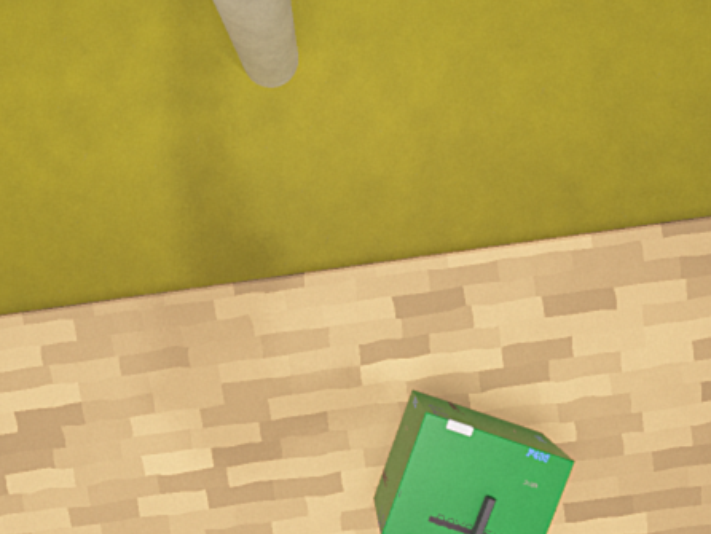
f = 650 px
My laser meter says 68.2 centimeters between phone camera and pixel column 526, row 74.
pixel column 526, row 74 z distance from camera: 68.2 centimeters
